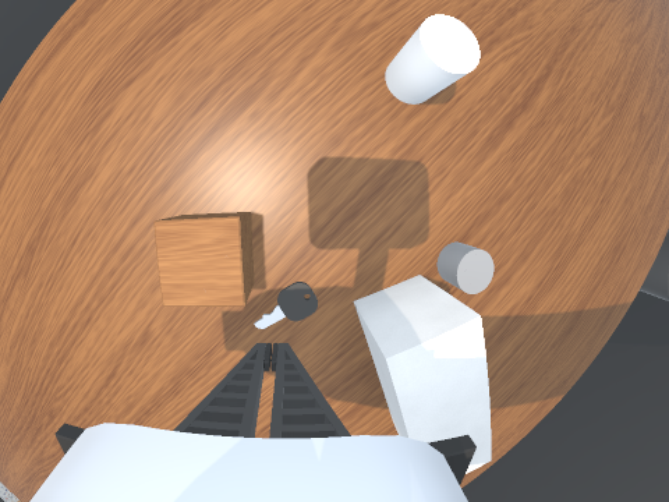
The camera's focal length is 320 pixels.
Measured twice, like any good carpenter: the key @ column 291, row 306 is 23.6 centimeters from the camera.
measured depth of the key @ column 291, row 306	23.6 centimeters.
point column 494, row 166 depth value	24.3 centimeters.
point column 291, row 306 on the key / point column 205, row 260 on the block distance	8.4 centimeters.
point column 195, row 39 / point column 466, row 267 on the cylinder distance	26.9 centimeters.
